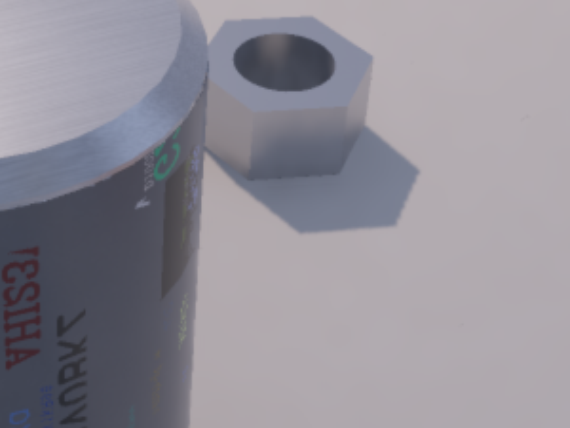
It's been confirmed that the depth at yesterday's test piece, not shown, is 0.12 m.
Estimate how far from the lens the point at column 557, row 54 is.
0.426 m
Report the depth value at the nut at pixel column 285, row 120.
0.365 m
